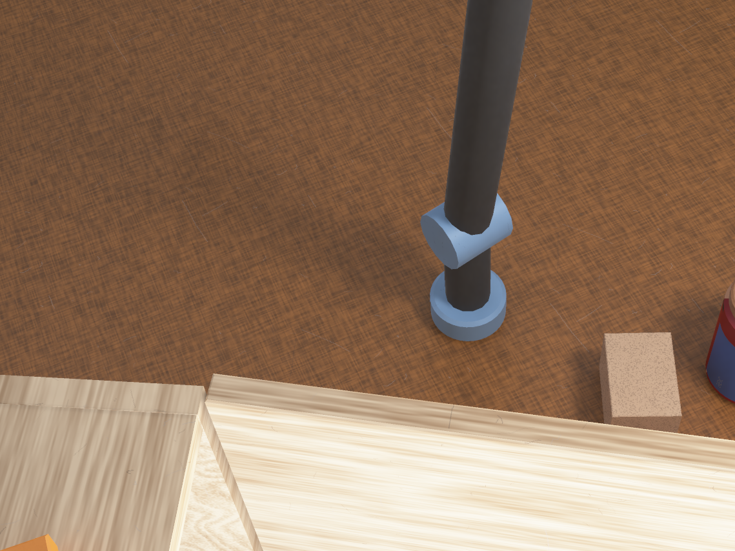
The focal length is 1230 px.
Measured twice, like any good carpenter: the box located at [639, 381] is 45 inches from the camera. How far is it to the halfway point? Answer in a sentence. That comes to 22.5 inches.
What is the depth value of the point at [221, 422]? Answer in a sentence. The point at [221, 422] has a depth from the camera of 20.7 inches.
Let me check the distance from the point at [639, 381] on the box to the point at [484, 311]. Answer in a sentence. The straight-line distance between the point at [639, 381] on the box and the point at [484, 311] is 6.9 inches.
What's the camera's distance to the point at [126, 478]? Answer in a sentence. The point at [126, 478] sits 19.5 inches from the camera.
